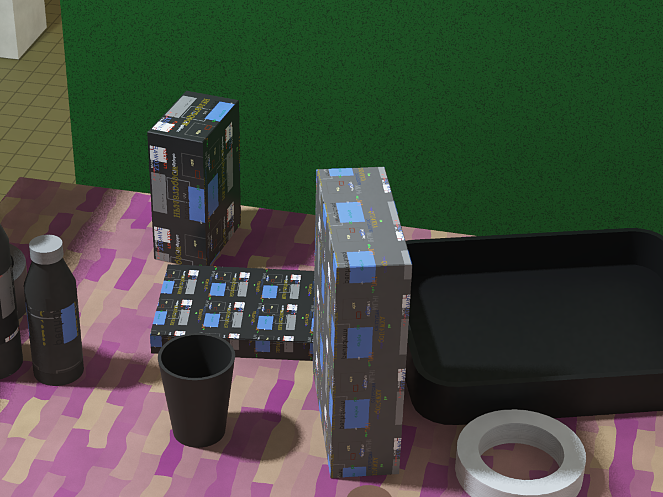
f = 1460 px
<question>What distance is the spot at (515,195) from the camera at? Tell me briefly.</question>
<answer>The spot at (515,195) has a depth from the camera of 1.8 meters.</answer>
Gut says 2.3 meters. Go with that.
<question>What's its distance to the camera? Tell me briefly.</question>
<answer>Along the camera's viewing axis, the spot at (515,195) is 1.8 meters out.</answer>
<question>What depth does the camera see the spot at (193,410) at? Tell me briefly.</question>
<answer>The depth of the spot at (193,410) is 1.3 meters.</answer>
